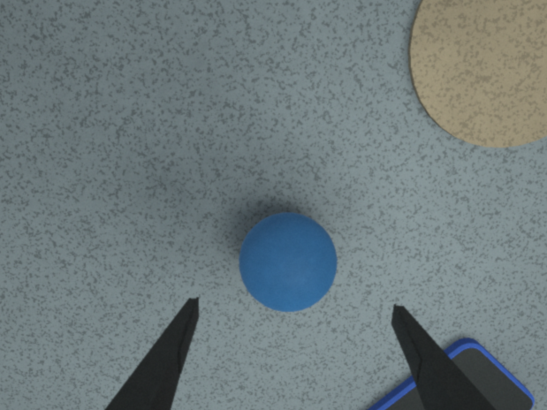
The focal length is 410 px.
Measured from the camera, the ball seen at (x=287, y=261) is 17.8 cm away.
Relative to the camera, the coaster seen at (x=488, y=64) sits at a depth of 19.1 cm.
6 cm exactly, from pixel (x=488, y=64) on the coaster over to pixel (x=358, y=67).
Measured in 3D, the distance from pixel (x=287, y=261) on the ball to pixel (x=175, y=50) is 11.2 cm.
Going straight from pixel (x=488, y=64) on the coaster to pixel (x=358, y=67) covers 6 cm.
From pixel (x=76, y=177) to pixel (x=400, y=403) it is 22.6 cm.
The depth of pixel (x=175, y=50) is 19.4 cm.
